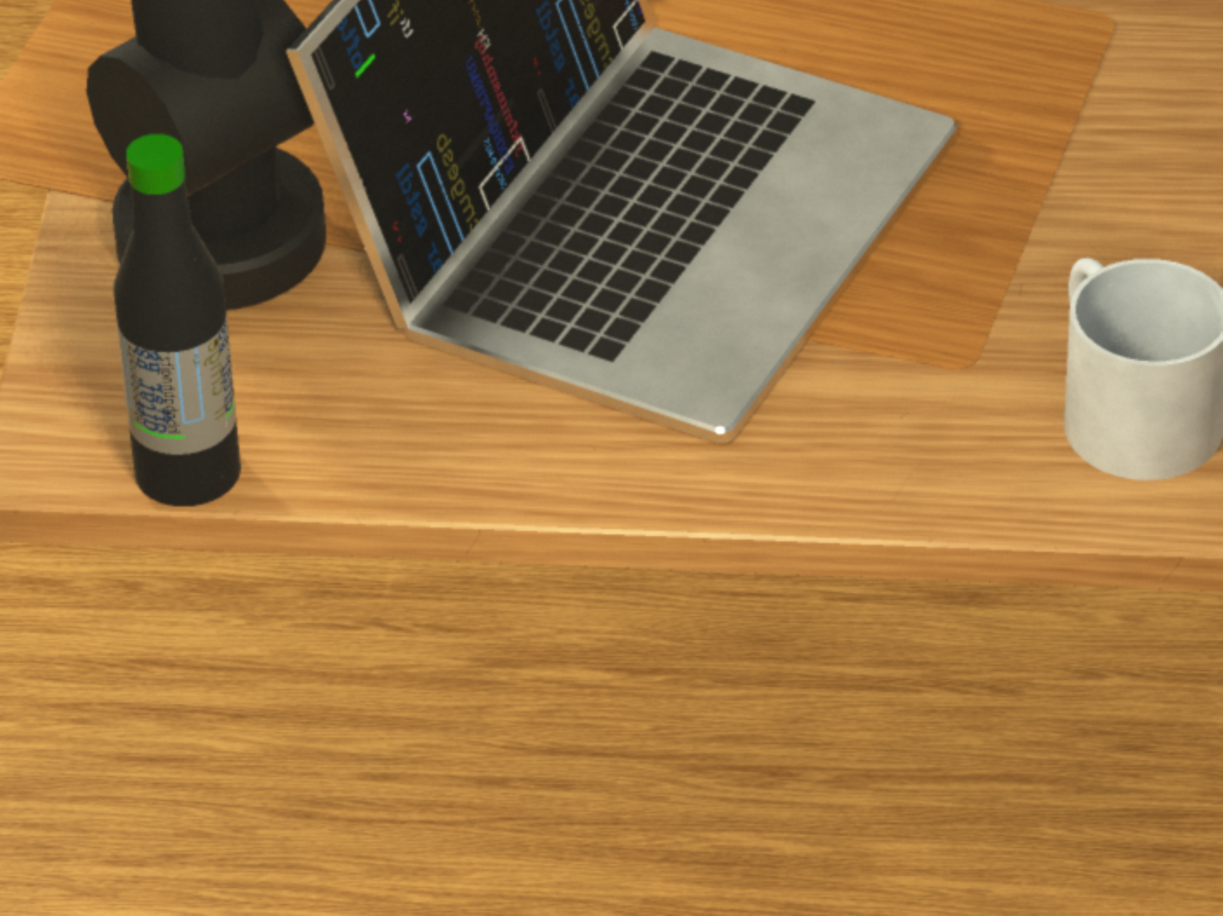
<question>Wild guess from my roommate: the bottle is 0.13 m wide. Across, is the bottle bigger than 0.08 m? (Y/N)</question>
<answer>N</answer>
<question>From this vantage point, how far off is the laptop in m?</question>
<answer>3.03 m</answer>
